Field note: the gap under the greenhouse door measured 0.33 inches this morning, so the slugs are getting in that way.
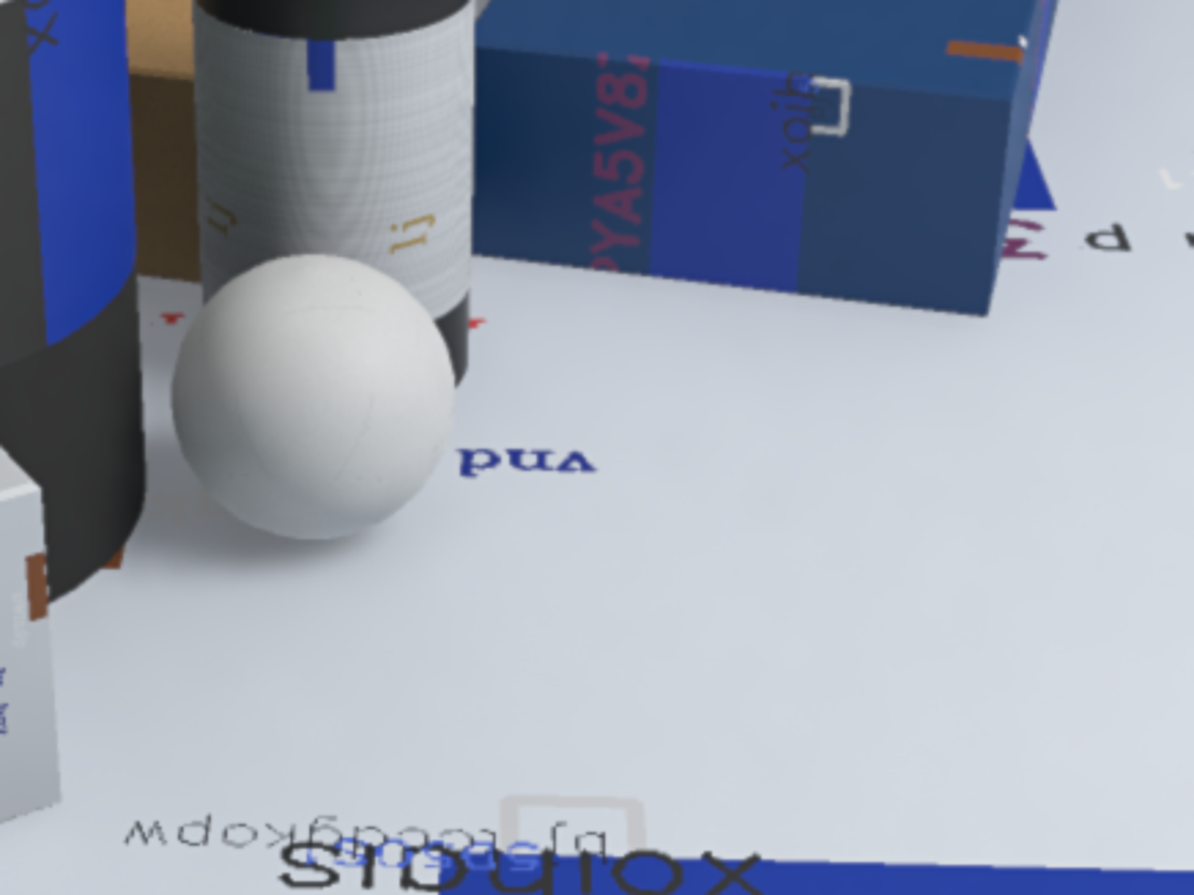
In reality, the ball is 1.6 inches wide.
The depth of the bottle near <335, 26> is 16.7 inches.
